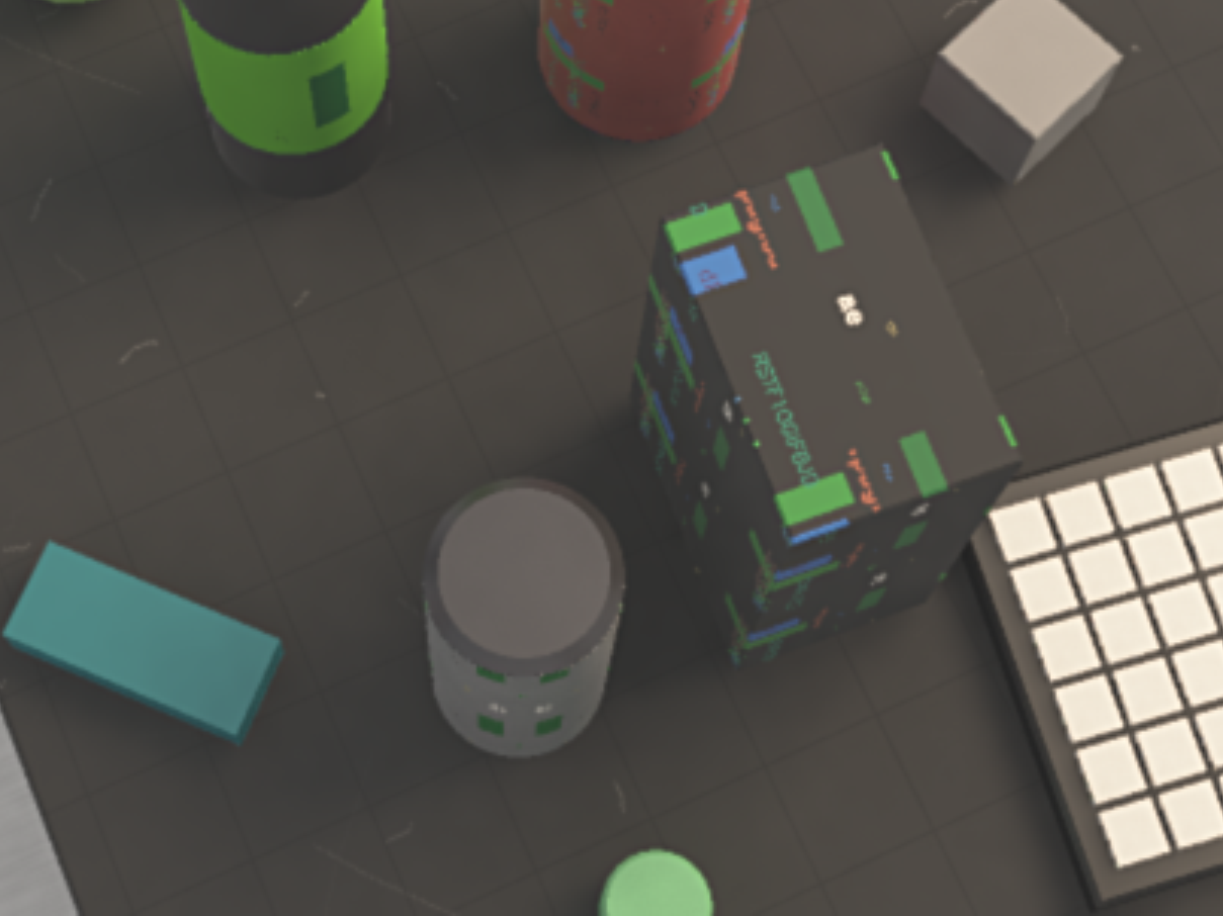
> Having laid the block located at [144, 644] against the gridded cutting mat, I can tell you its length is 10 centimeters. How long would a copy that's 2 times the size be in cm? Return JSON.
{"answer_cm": 20}
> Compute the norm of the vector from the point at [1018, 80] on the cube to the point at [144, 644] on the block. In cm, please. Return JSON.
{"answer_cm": 41.2}
